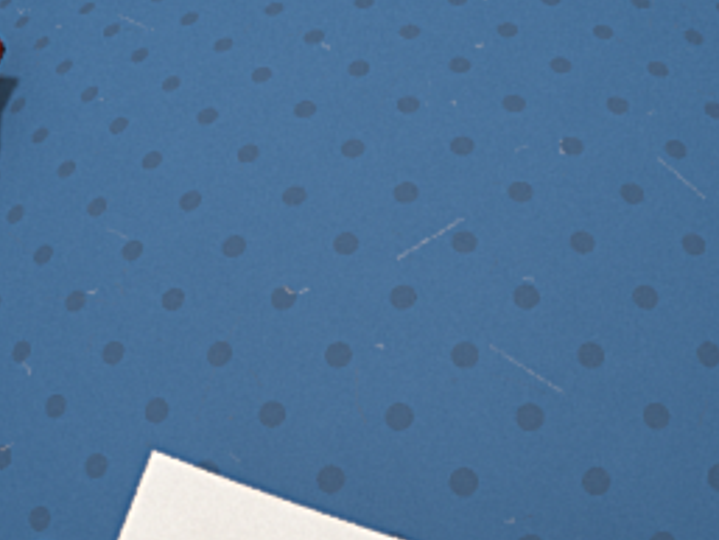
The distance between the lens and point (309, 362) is 6.7 inches.
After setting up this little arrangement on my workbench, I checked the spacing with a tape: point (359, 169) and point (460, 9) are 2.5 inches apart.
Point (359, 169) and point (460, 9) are 2.5 inches apart.
